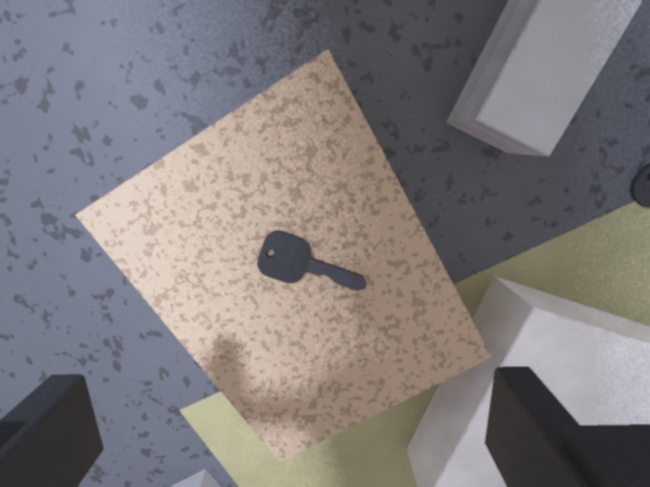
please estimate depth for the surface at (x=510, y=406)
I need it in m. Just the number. 0.075
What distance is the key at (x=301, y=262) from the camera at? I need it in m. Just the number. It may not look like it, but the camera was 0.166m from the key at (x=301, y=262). 0.166
